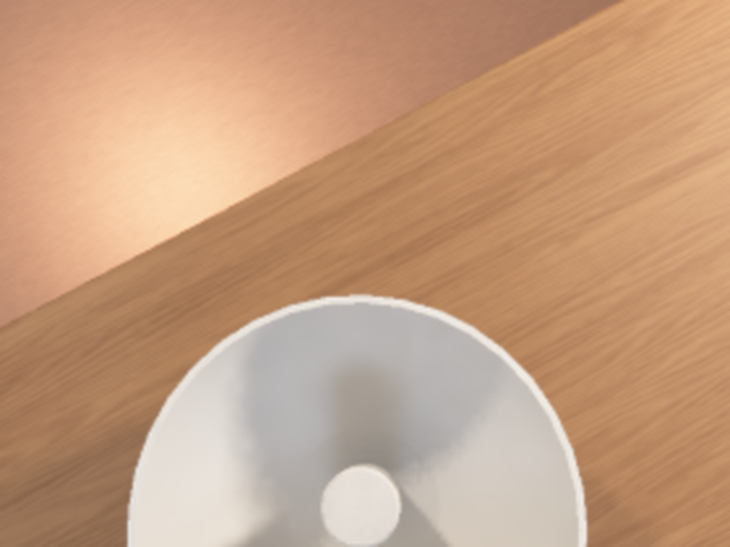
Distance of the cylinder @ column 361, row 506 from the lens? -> 341 mm
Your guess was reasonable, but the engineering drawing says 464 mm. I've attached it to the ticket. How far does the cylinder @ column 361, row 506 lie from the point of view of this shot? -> 464 mm
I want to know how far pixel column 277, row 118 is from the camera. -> 1572 mm
